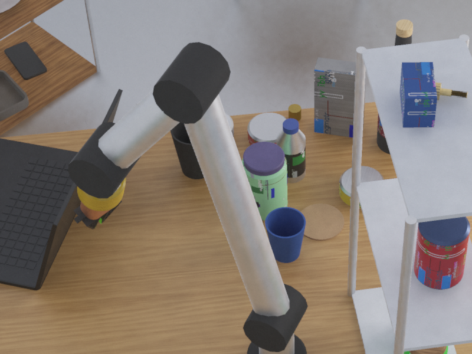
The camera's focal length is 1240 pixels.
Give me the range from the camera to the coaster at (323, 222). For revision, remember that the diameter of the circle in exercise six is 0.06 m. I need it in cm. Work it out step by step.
Physical span ≈ 7.2 cm
Edges: (305, 224), (343, 219)
Span in the image = √((343 - 305)² + (224 - 219)²) = 38 px
Distance from the camera = focal length · physical span / span in the image = 1240 · 7.2 / 38 = 234.9 cm
